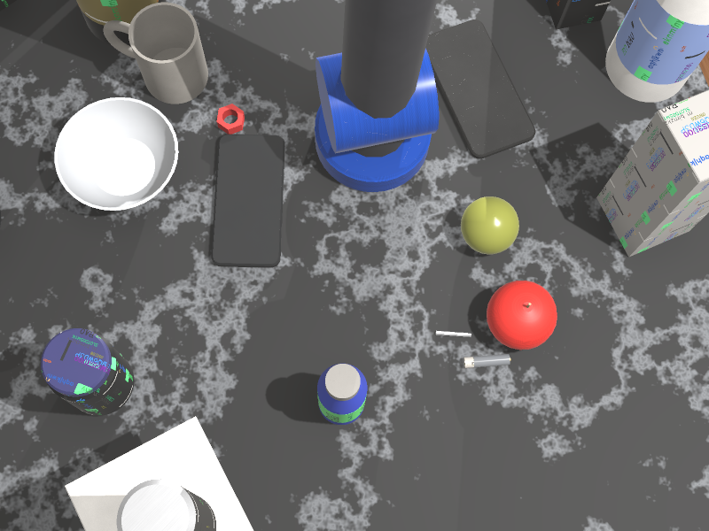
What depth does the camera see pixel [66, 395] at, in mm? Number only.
845
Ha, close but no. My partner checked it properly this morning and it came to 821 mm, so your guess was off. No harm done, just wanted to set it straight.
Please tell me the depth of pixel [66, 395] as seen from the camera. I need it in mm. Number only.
821
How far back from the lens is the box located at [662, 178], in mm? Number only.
838
